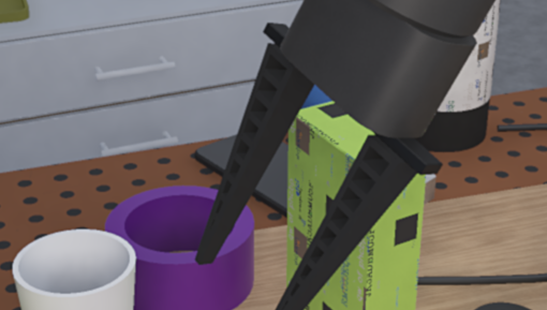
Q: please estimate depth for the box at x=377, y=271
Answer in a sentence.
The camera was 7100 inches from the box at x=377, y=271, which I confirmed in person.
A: That 7100 inches doesn't fit this picture. I'd estimate 25.1 inches.
